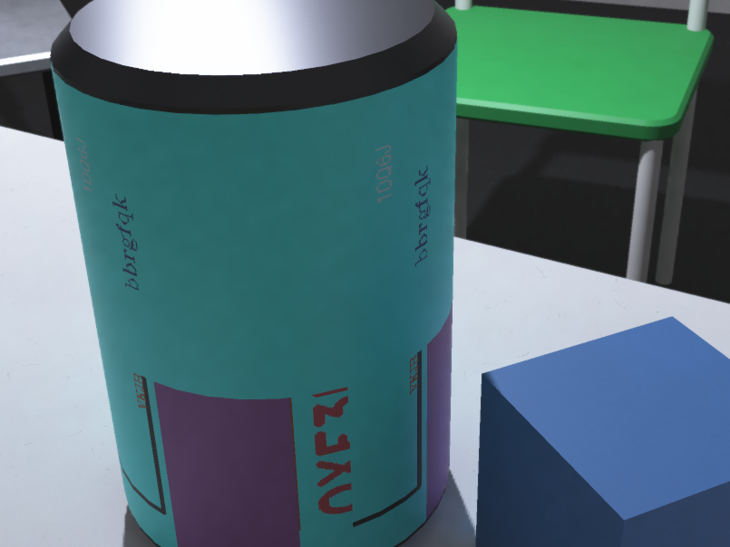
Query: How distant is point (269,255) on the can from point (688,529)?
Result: Roughly 3.3 inches
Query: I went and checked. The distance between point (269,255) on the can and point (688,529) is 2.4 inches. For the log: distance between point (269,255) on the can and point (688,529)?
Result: 2.4 inches
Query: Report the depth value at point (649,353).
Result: Roughly 6.3 inches
